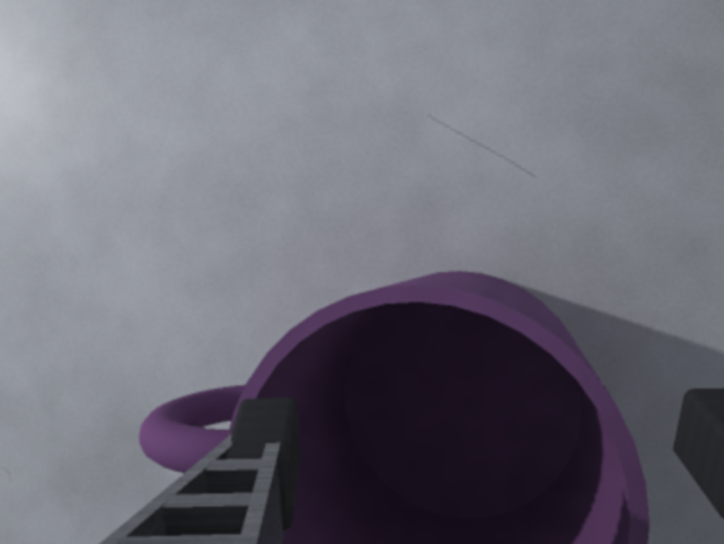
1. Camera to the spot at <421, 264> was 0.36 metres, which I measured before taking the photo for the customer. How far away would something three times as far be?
1.08 metres
